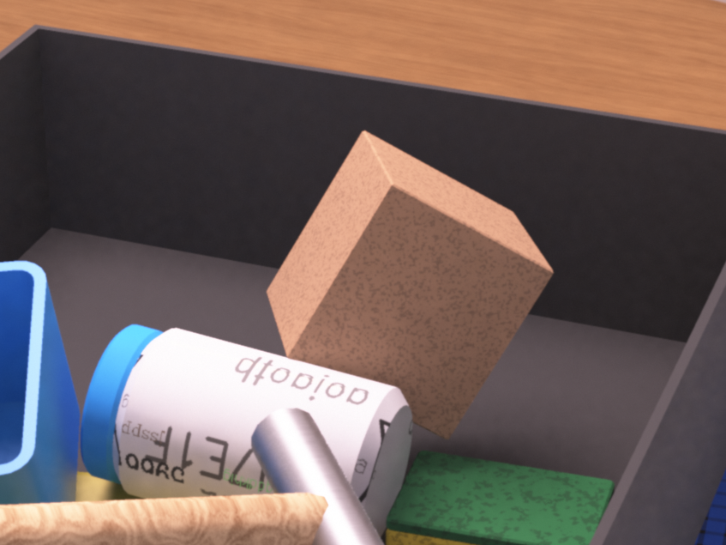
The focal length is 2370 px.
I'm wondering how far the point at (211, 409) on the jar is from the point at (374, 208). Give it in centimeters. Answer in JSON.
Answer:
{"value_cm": 11}
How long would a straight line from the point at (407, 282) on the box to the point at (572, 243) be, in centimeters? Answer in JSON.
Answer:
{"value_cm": 21}
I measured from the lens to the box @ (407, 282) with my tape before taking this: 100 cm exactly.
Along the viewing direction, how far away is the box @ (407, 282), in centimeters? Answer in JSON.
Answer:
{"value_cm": 100}
